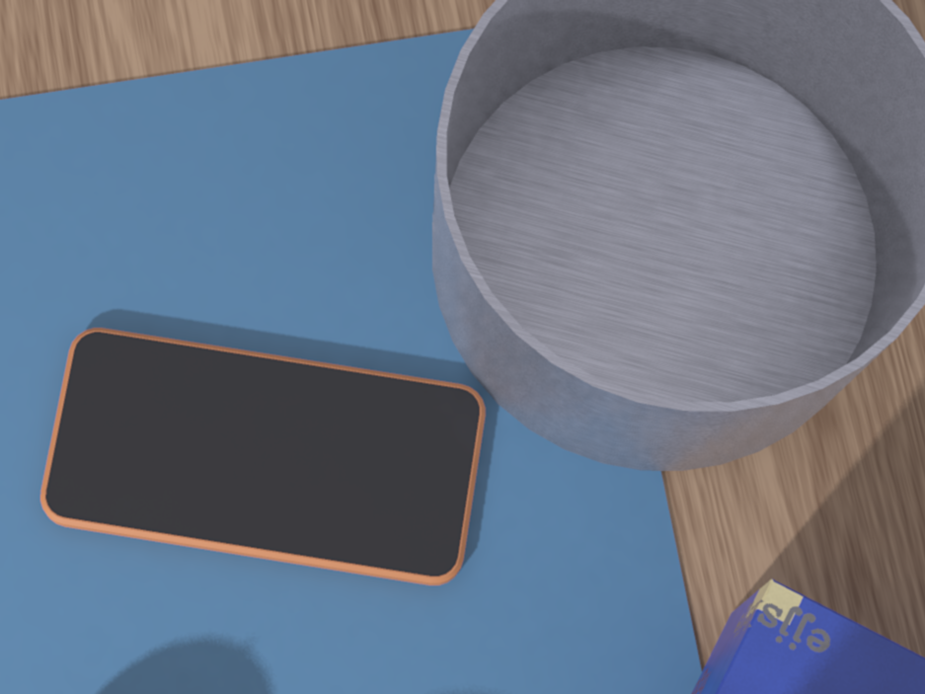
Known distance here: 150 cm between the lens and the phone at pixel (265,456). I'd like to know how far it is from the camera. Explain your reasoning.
Distance from the camera ~ 150.0 cm (given)
There's nothing to calculate: the depth is 150.0 cm.
